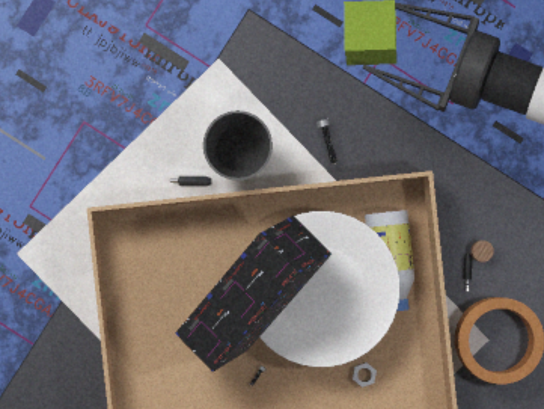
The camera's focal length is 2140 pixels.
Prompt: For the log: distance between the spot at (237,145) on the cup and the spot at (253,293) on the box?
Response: 0.24 m.

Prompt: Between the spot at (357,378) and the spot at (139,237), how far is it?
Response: 0.31 m.

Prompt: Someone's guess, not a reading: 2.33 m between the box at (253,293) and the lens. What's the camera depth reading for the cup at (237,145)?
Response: 2.53 m.

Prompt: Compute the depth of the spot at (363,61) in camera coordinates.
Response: 2.36 m.

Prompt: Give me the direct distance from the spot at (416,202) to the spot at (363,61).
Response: 0.25 m.

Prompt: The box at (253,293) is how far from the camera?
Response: 2.36 m.

